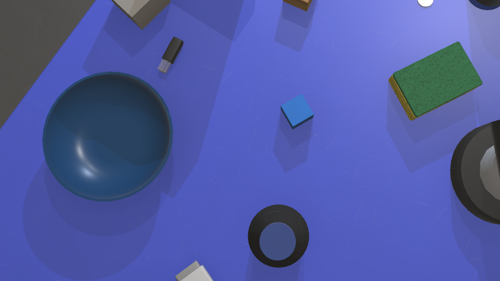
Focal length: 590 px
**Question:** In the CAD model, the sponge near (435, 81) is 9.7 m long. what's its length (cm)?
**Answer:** 9.7 m can't be right. It looks like about 9.7 cm.

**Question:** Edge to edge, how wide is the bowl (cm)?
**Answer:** about 15.2 cm

